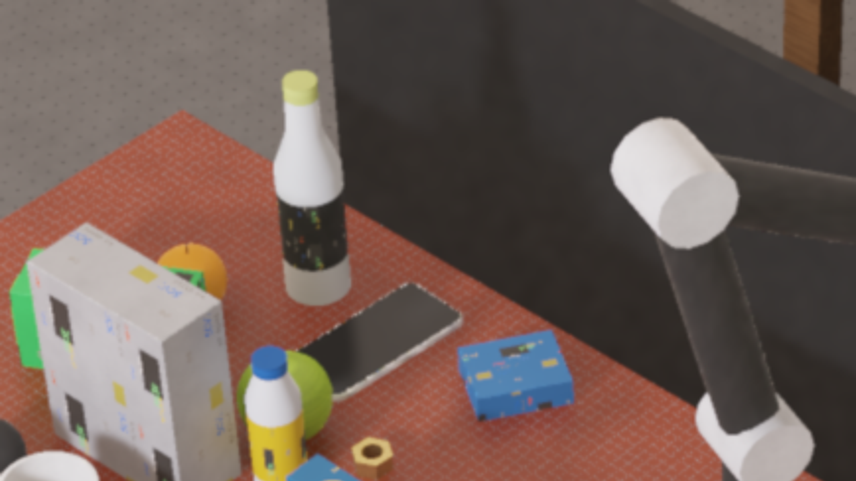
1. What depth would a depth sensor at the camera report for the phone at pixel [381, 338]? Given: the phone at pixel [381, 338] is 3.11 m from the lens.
3.11 m
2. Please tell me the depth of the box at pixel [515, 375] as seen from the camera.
Around 3.04 m
